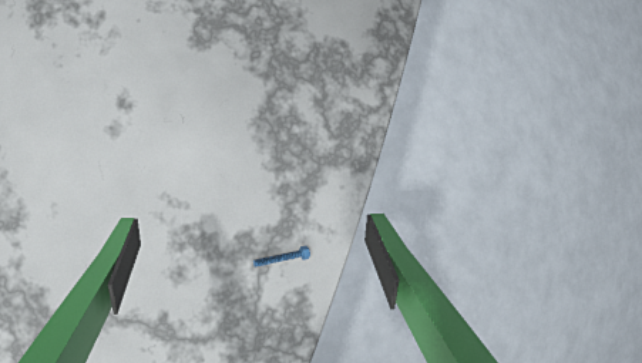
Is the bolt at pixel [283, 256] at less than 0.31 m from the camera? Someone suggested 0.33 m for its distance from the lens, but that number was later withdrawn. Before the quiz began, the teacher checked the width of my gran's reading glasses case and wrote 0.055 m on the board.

Yes

